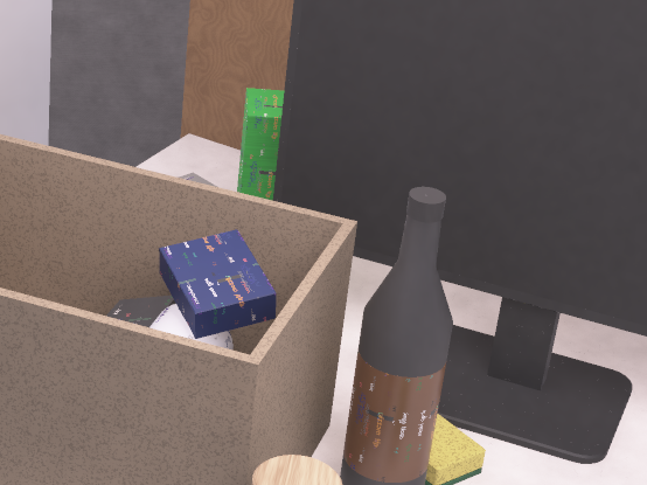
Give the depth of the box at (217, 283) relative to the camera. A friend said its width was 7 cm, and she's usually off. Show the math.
Real size ~ 8.0 cm
Endpoints: (171, 295), (262, 272)
Apparent size = sqrt((262 - 171)**2 + (295 - 272)**2) = 94 px
Focal length ~ 1650 px
Distance from the camera = focal length * real size / apparent size = 1650 * 8.0 / 94 = 140.4 cm
